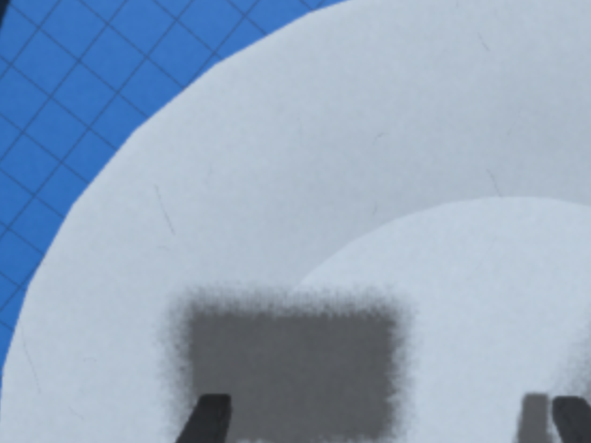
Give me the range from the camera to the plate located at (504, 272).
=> 173 mm
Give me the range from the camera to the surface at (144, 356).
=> 172 mm
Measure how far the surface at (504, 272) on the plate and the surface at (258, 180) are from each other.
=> 61 mm
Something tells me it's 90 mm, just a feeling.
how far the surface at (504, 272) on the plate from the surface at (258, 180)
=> 61 mm
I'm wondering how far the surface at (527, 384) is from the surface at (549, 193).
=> 48 mm
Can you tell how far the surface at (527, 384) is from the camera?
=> 181 mm
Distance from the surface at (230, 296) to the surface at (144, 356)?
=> 23 mm
